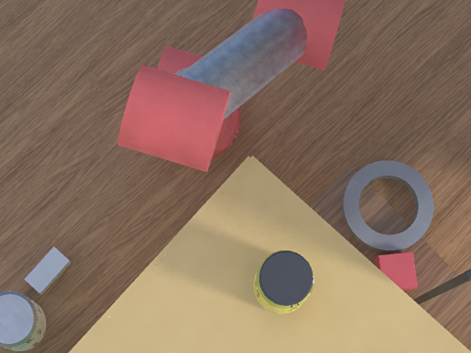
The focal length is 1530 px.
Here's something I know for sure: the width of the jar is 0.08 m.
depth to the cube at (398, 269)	2.25 m.
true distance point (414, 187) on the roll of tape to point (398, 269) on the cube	0.13 m.
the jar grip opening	0.08 m.
